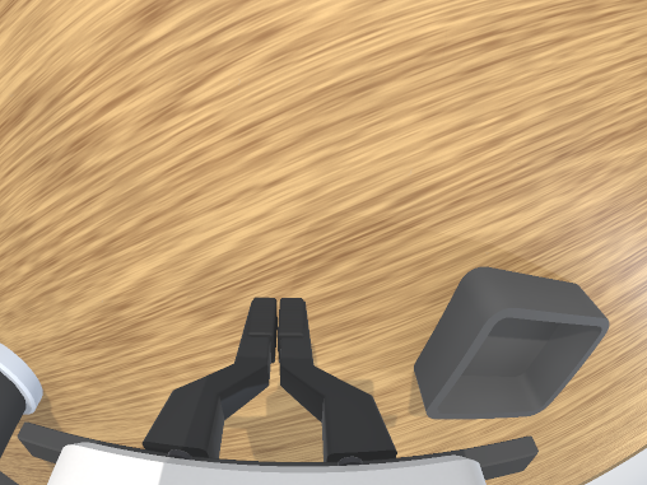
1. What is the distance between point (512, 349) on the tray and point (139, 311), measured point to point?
0.26 metres
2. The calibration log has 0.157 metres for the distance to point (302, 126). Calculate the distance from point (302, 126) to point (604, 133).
0.162 metres
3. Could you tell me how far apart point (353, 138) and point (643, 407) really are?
0.509 metres
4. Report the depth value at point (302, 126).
0.157 metres
